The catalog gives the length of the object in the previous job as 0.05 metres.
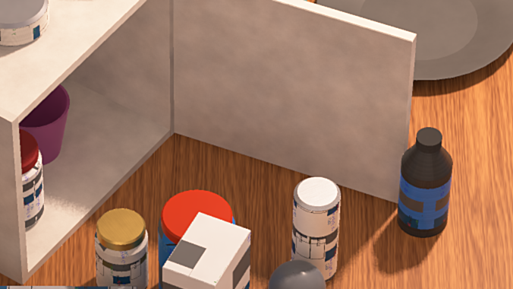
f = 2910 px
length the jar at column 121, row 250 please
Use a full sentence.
The longest visible dimension of the jar at column 121, row 250 is 0.09 metres.
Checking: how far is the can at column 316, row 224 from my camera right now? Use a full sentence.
The depth of the can at column 316, row 224 is 3.3 metres.
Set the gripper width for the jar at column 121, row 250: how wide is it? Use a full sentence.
Measured across, the jar at column 121, row 250 comes to 0.06 metres.
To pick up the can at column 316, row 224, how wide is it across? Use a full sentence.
For the can at column 316, row 224, the width is 0.05 metres.
